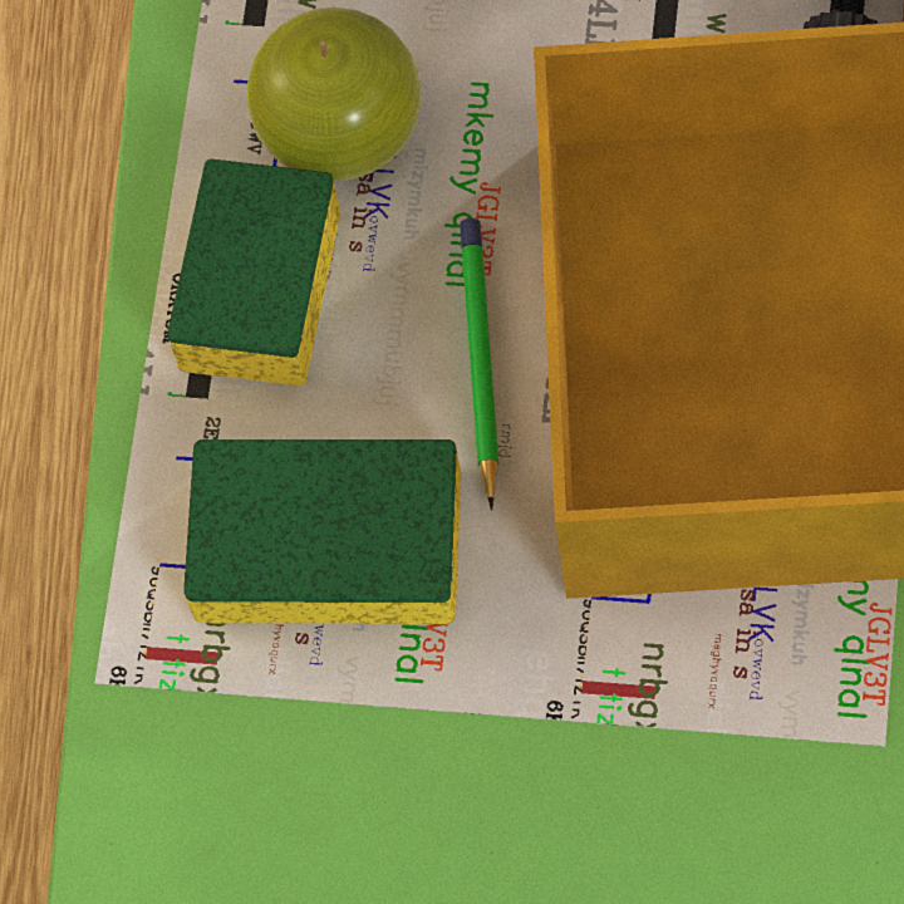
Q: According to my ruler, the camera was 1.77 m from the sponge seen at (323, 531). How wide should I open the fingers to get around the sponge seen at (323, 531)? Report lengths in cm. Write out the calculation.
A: Depth = 177.0 cm (as stated)
Opposite edges: (322, 440), (322, 623)
Span in the image = 623 − 440 = 183 px
Focal length ≈ 4090 px
Real span = depth × span in the image / focal length = 177.0 × 183 / 4090 = 7.9 cm
